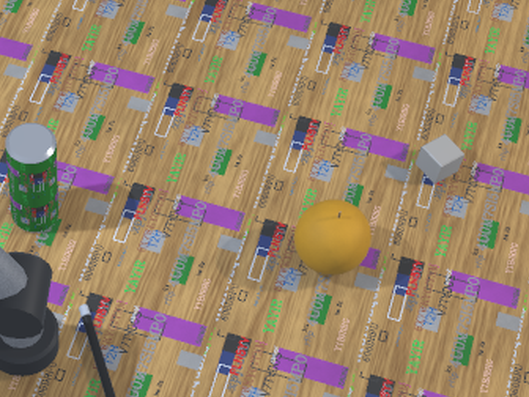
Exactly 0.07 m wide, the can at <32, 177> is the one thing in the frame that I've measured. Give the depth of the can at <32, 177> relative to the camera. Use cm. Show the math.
Physical size = 7.0 cm (as stated)
Edge pixels: (8, 178), (57, 176)
Apparent size = sqrt((57 - 8)^2 + (178 - 176)^2) = 49 px
Focal length: about 1270 px
Distance from the camera = focal length * physical size / apparent size = 1270 * 7.0 / 49 = 181.4 cm
